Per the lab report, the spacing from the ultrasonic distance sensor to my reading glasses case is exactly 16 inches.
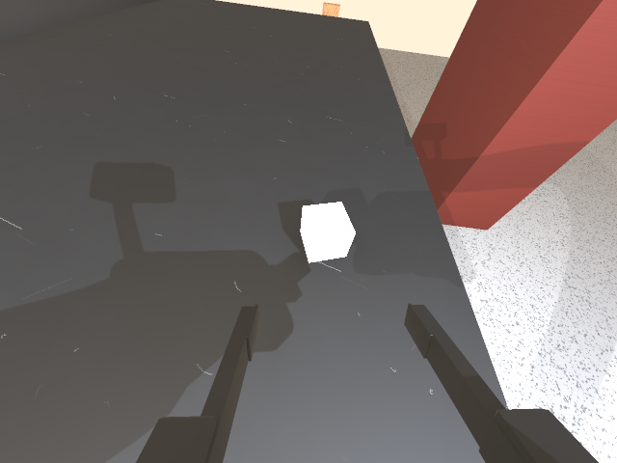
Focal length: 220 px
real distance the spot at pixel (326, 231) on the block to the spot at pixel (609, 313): 61.9 inches
